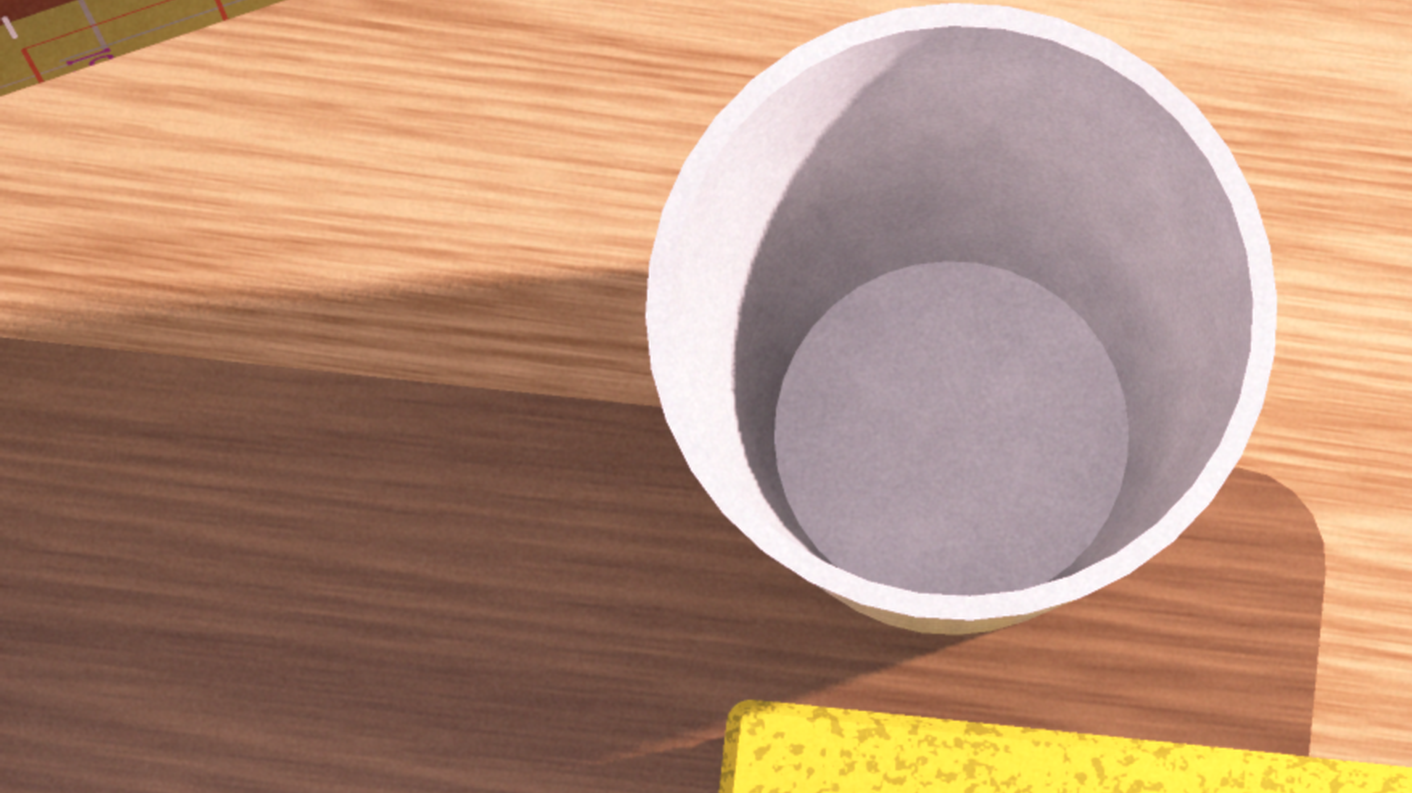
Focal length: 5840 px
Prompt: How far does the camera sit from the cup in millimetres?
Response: It's roughly 831 mm from the lens.

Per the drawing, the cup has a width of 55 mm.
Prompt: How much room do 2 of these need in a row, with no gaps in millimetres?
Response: Going by the figure you gave, it's 110 mm.

